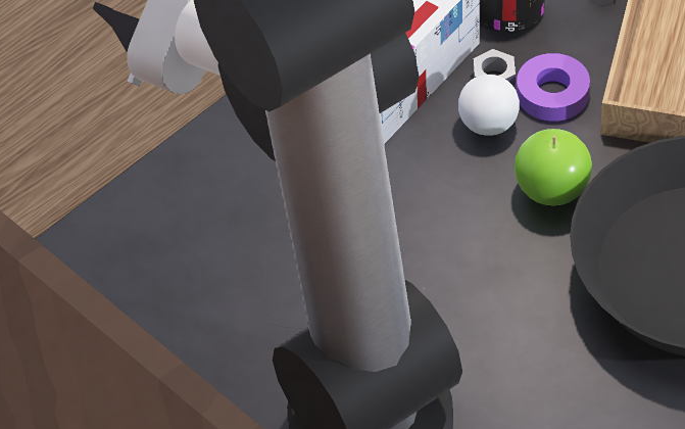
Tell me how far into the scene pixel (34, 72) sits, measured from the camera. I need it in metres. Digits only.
3.27

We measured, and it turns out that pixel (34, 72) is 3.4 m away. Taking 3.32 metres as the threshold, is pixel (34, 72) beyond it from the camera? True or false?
true

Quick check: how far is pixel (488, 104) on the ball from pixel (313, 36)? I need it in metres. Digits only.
0.6

